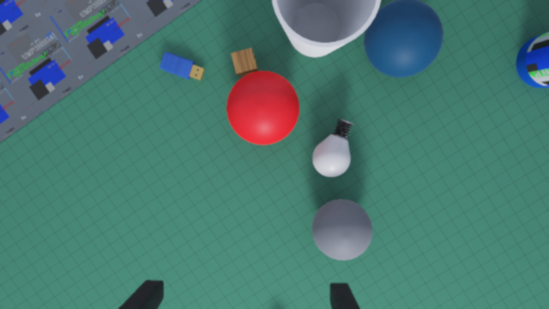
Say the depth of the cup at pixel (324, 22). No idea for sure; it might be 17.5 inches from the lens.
14.3 inches
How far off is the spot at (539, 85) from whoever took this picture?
14 inches
